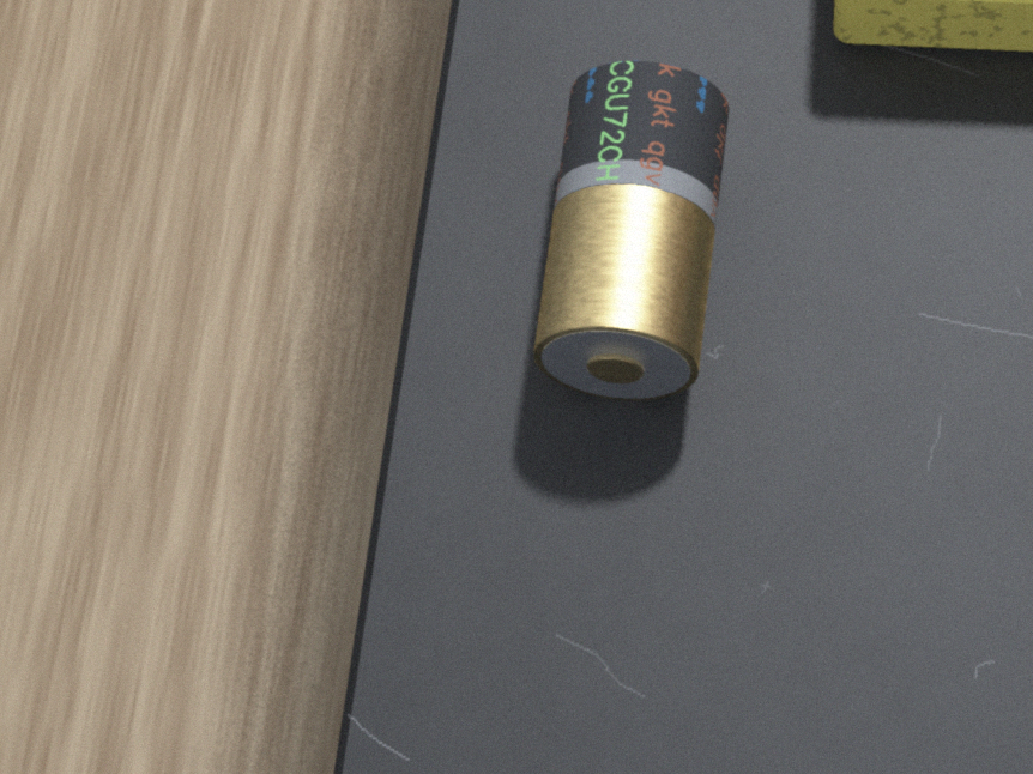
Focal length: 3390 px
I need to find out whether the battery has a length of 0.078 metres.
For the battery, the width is 0.032 metres.
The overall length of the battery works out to 0.068 metres.
